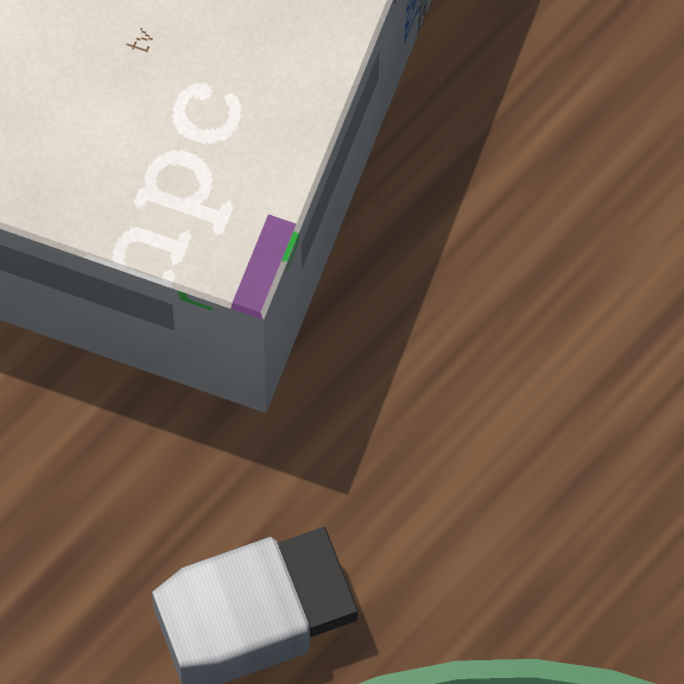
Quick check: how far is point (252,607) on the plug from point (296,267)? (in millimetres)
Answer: 56 mm
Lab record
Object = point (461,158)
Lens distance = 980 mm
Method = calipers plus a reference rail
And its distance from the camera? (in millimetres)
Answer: 980 mm
